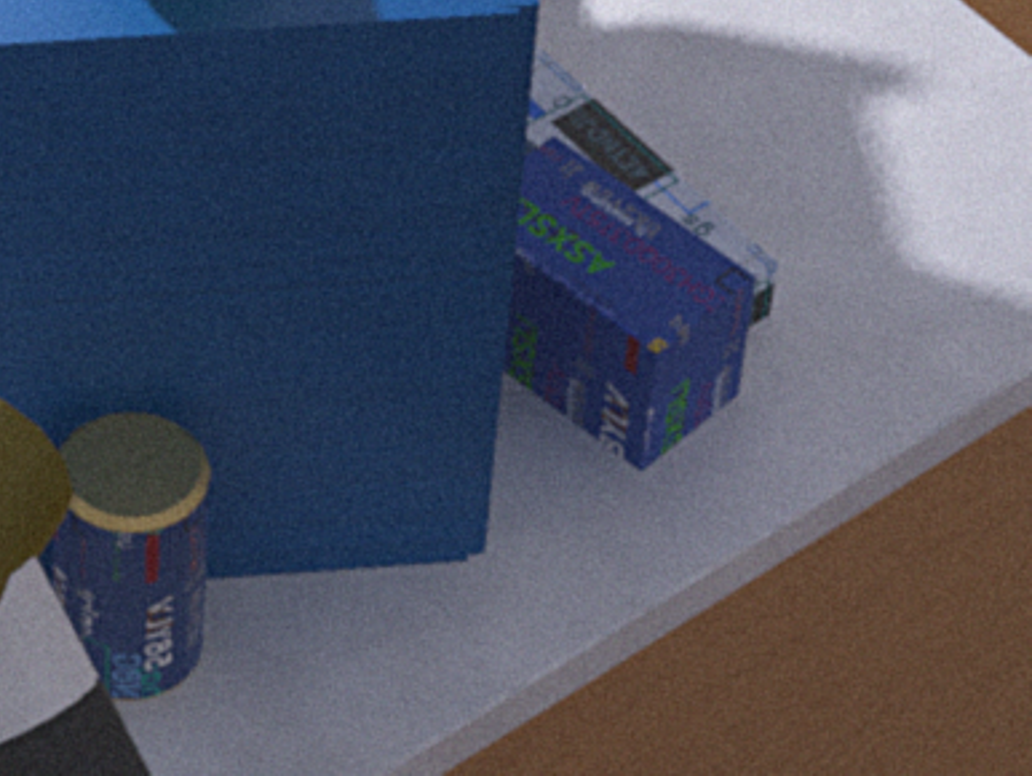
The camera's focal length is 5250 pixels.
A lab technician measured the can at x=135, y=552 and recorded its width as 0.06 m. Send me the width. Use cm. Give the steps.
Physical span = 6.0 cm (given)
There's nothing to calculate: the width is 6.0 cm.
